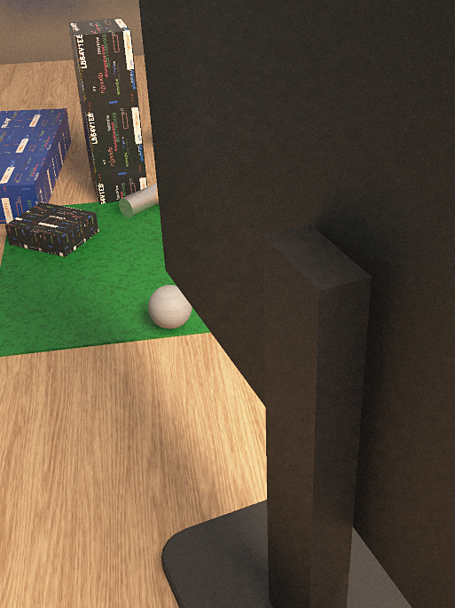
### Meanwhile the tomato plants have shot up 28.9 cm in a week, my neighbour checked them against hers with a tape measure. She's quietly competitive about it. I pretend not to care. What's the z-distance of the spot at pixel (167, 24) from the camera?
The camera is separated from the spot at pixel (167, 24) by 49.4 cm.

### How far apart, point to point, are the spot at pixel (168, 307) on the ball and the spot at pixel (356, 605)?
A straight line from the spot at pixel (168, 307) on the ball to the spot at pixel (356, 605) would be 36 cm long.

